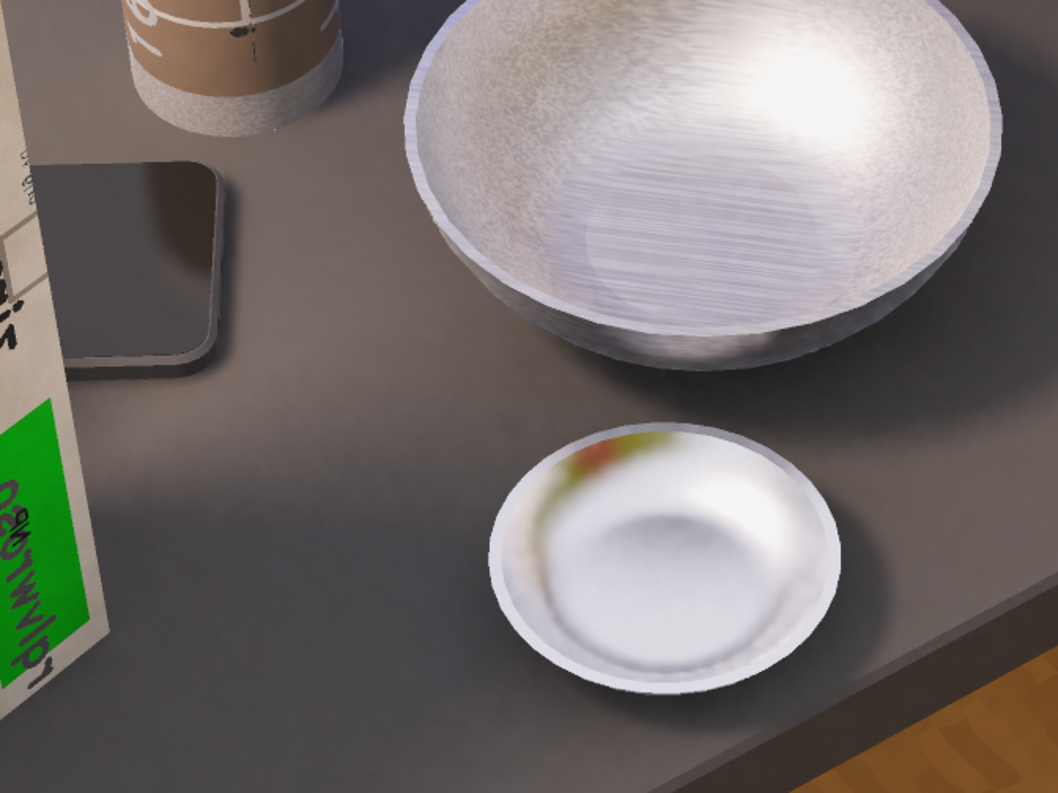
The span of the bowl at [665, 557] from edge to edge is 8.4 centimetres.
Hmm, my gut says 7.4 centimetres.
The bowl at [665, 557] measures 8.4 centimetres across.
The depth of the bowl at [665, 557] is 96 centimetres.
